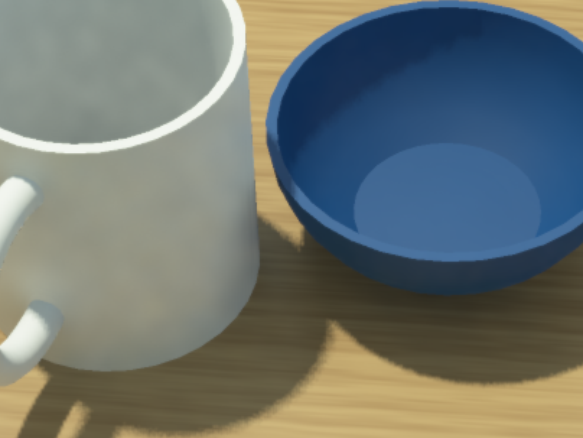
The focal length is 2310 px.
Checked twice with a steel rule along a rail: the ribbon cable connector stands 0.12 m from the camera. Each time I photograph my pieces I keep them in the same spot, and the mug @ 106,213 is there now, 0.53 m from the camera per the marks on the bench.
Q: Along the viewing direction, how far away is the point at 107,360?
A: 0.569 m.
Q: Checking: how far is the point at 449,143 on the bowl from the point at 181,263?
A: 0.1 m.
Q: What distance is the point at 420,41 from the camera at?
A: 0.612 m.
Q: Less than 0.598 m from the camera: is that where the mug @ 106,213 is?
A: Yep.
